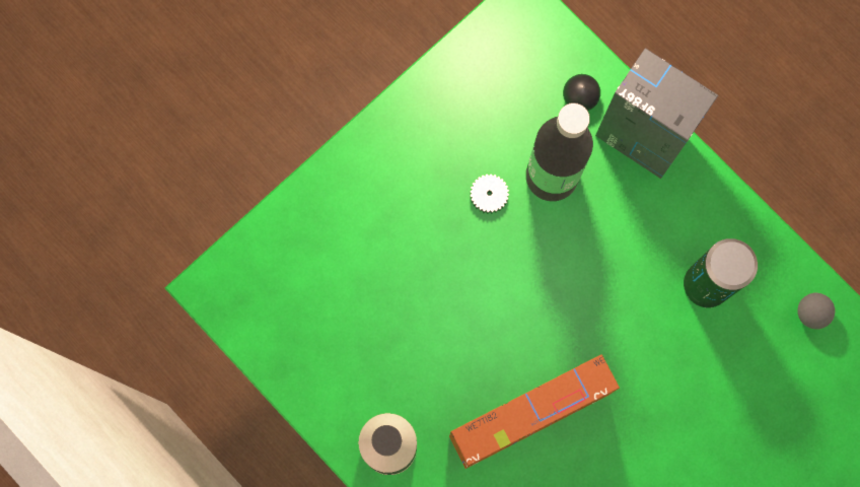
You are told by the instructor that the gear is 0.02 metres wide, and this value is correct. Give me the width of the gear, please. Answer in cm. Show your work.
Actual span = 2.0 cm (your figure)
There's nothing to calculate: the width is 2.0 cm.
